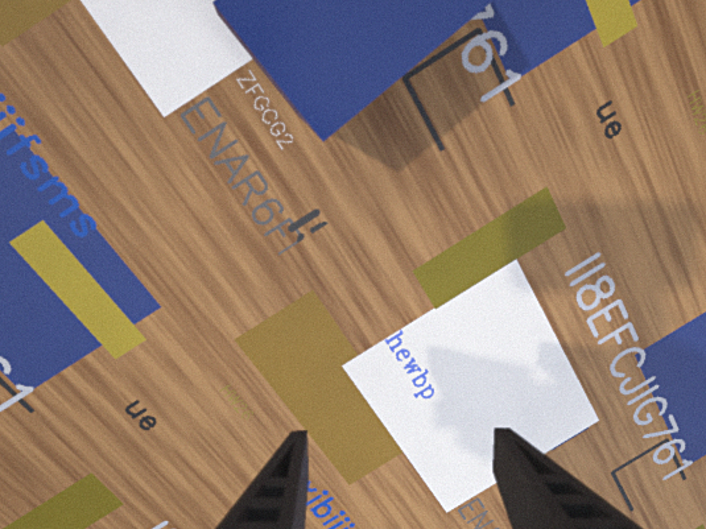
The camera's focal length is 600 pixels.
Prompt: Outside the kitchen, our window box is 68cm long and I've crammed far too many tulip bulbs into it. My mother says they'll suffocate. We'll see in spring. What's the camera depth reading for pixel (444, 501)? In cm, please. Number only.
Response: 25.4

